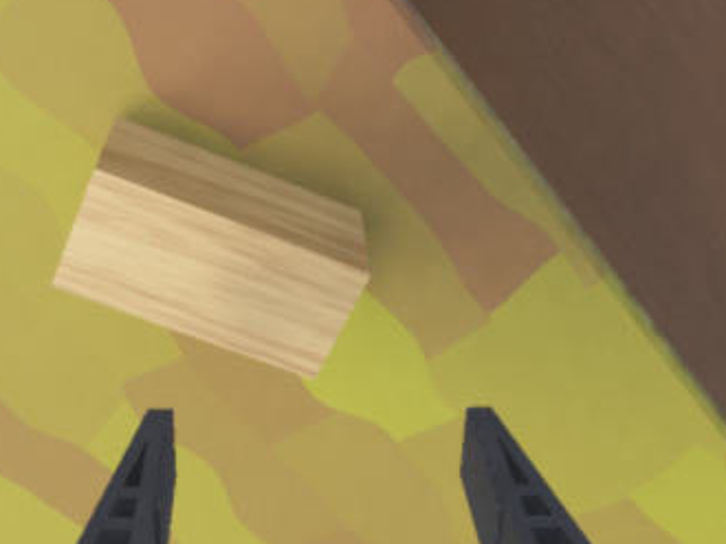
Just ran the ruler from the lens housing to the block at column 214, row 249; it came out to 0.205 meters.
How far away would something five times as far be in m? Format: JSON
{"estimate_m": 1.025}
